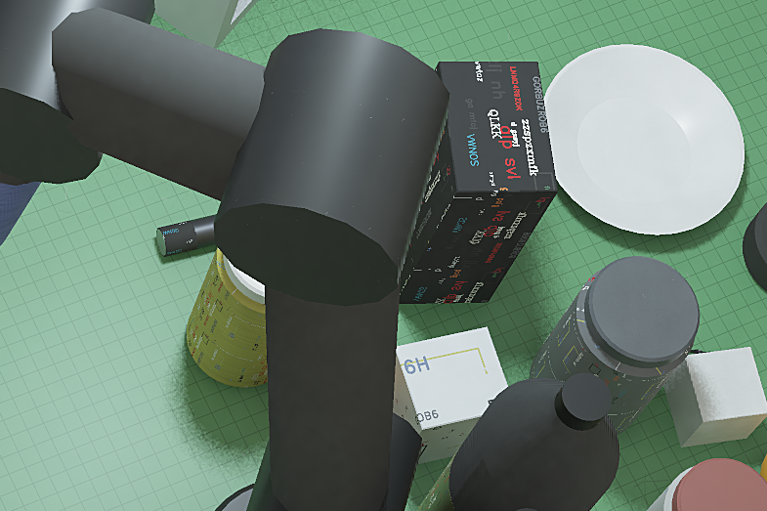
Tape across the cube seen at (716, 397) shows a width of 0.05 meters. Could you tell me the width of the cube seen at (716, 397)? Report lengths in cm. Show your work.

Real size ≈ 5.0 cm (from the question)
No estimate is needed, so the answer is 5.0 cm.
